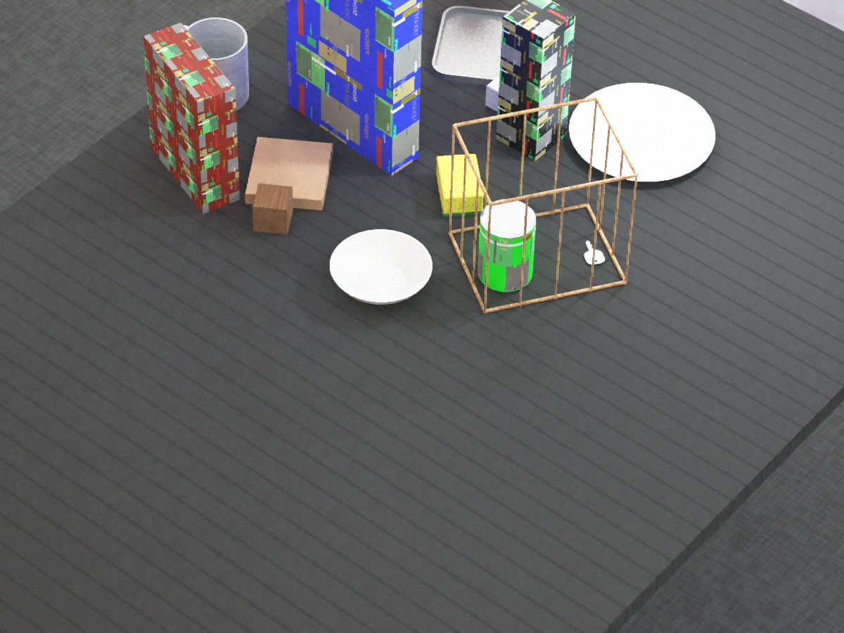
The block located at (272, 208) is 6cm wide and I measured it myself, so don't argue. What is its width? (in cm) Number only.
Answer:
6
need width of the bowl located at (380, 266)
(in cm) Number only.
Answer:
15
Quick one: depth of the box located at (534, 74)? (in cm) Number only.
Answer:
424
